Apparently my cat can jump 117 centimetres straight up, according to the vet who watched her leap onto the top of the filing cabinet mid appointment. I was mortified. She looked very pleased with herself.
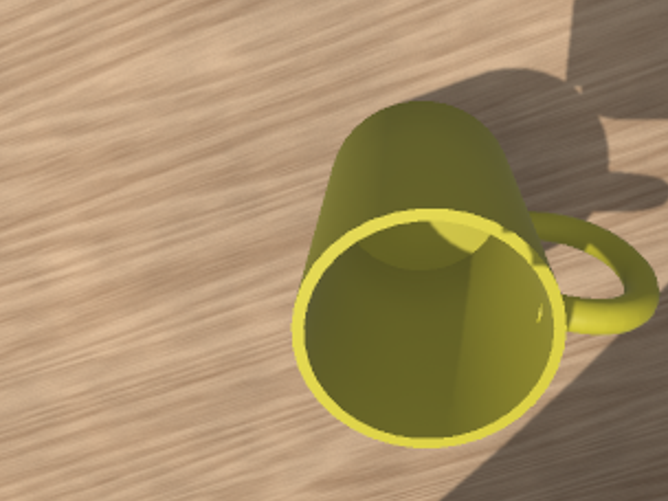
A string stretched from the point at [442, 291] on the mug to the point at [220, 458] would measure 13 centimetres.
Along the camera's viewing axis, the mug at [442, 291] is 28 centimetres out.
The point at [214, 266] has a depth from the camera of 31 centimetres.
